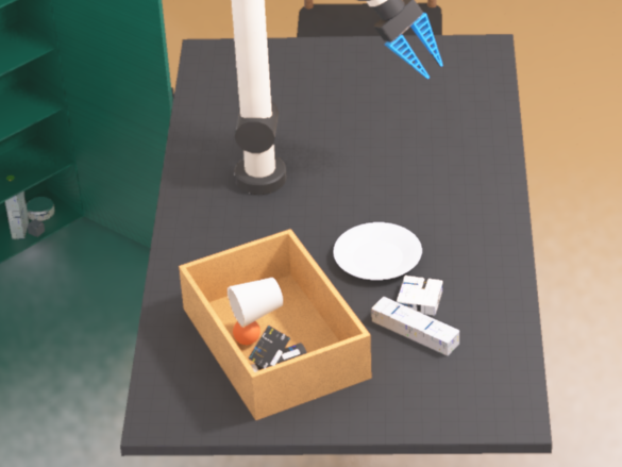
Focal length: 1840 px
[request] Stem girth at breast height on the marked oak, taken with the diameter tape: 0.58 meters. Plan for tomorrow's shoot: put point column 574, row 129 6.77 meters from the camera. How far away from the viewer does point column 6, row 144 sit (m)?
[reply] 5.56 meters
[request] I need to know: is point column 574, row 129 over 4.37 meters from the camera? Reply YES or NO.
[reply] YES
